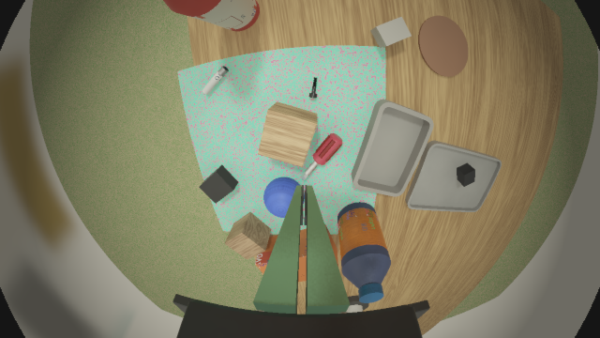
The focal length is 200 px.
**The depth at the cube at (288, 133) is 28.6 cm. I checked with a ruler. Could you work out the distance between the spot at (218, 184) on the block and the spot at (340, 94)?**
Around 29.3 cm

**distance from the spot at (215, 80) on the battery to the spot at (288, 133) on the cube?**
Around 17.1 cm

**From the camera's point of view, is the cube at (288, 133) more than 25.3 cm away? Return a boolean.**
True

